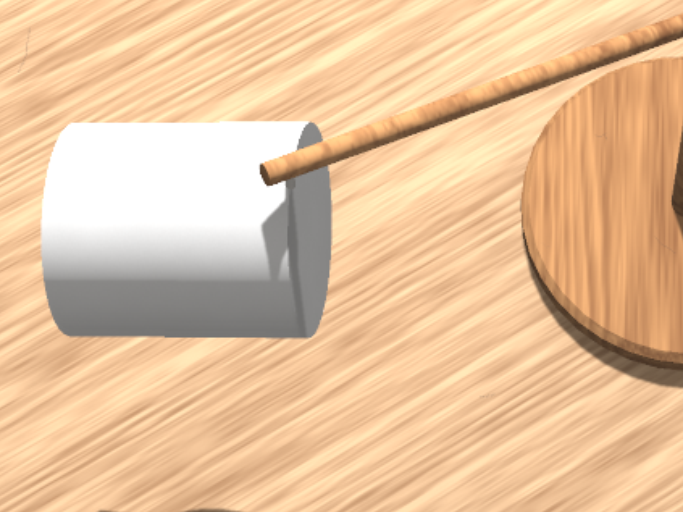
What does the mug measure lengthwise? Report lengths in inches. It comes to about 4 inches.
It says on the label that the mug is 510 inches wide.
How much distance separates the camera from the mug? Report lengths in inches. The mug sits about 33 inches away.
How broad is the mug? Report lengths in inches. I think there's been a mix-up: it looks like 2.8 inches, not 510 inches.
